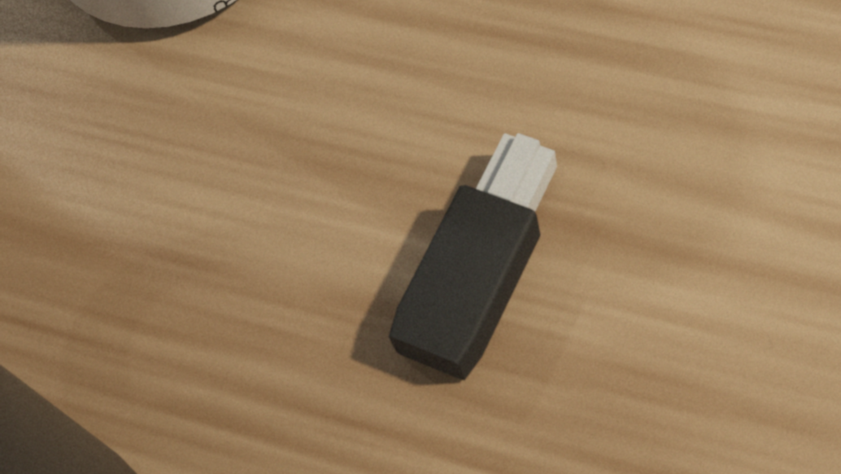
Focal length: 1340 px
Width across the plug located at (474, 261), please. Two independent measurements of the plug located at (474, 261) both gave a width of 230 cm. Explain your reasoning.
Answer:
230 cm can't be right, so I'll go by the picture.
Distance: about 27.0 cm
Opposite edges: (436, 230), (521, 273)
Size in pixels = sqrt((521 - 436)^2 + (273 - 230)^2) = 95 px
True size = distance * size in pixels / focal length = 27.0 * 95 / 1340 = 1.9 cm
